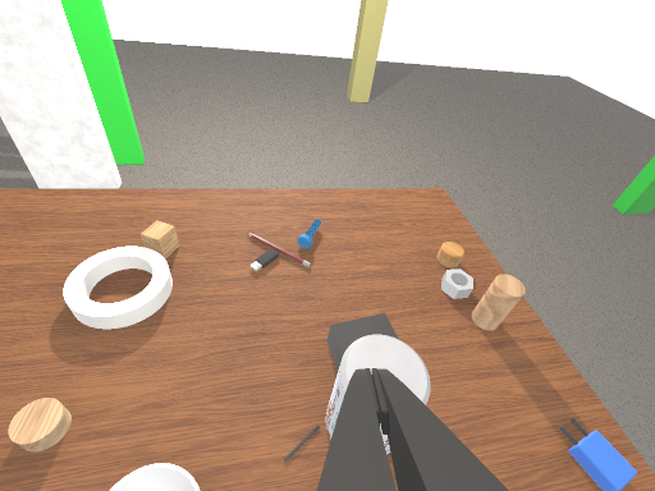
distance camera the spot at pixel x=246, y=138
About 2.433 meters
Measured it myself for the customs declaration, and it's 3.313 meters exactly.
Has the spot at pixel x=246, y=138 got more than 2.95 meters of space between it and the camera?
Yes
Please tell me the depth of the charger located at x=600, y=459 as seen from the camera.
About 0.45 meters
